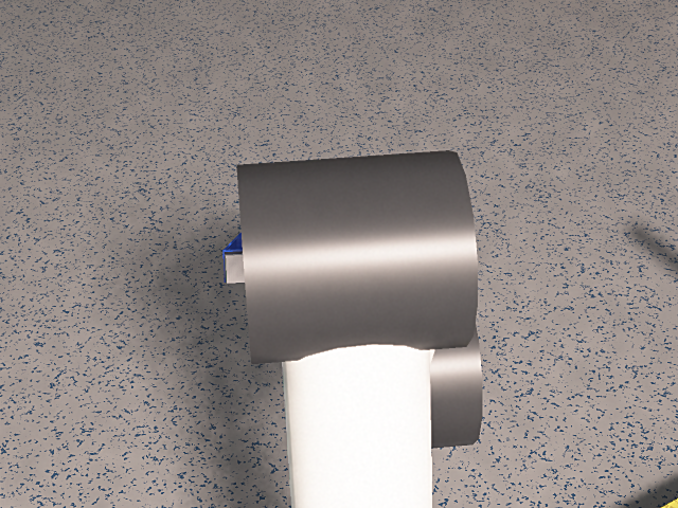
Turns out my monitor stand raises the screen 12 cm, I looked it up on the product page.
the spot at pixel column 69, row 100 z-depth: 142 cm
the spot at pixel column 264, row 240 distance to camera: 39 cm
